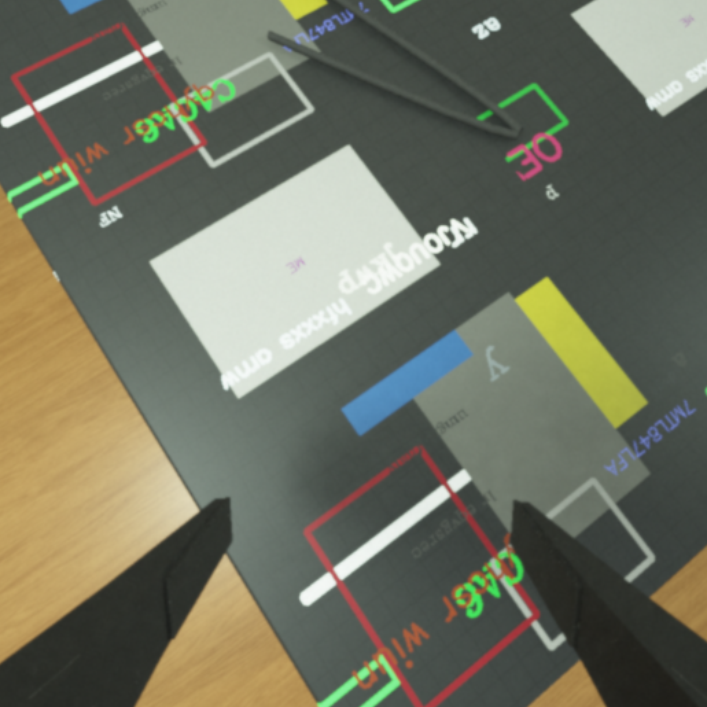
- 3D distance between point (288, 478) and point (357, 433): 1.2 inches
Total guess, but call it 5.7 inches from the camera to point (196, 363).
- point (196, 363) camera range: 5.6 inches
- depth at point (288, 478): 5.3 inches
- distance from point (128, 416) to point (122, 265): 30.8 inches
